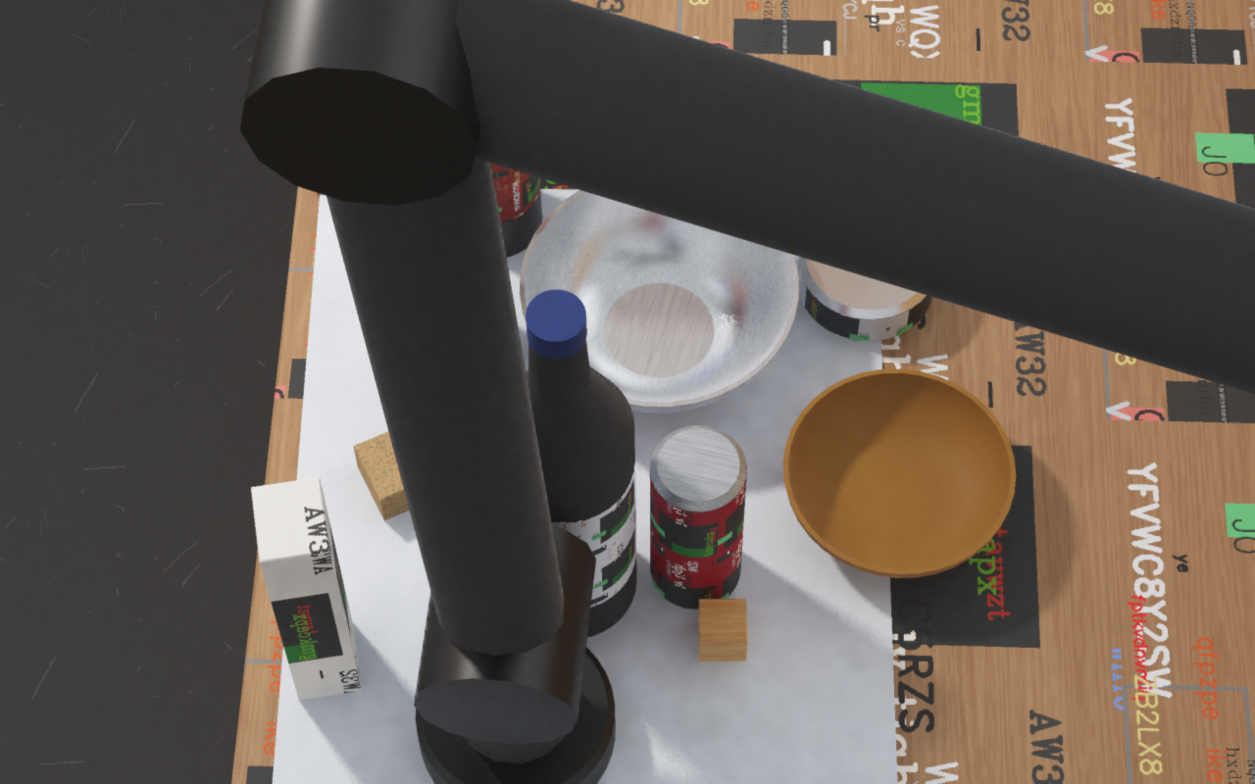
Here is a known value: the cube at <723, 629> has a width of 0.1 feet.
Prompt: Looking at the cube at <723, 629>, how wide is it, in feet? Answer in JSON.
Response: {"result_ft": 0.1}

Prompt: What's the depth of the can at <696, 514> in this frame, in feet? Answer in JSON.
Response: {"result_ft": 5.5}

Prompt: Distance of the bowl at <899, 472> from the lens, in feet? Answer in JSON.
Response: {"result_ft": 6}

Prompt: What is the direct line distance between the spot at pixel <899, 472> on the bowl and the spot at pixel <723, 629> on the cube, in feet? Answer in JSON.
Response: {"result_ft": 0.6}

